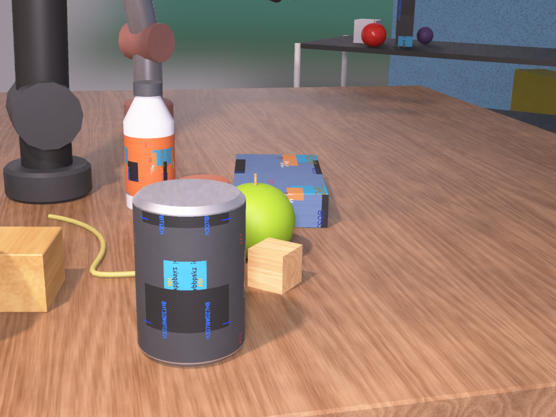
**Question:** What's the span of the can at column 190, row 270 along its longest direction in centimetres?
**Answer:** approximately 12.6 cm

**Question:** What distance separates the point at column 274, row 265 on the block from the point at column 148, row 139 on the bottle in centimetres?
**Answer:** approximately 25.4 cm

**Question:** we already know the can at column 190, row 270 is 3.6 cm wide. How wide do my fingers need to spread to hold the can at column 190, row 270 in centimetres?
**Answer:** 3.6 cm

